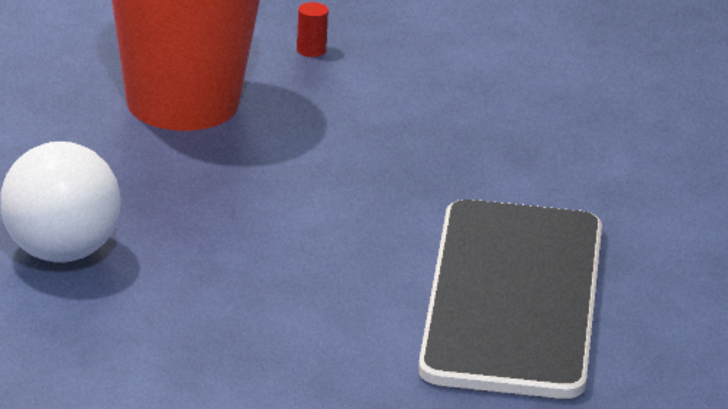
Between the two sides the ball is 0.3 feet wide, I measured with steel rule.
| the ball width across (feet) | 0.3 |
